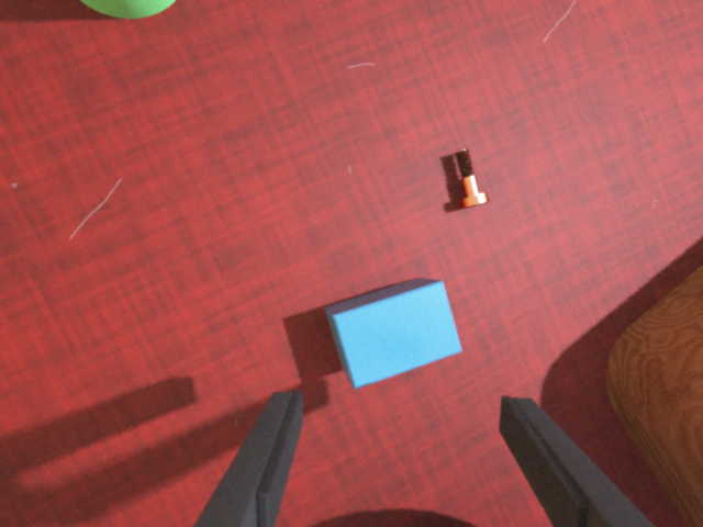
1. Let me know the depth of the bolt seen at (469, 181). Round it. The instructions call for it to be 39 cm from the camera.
16 cm
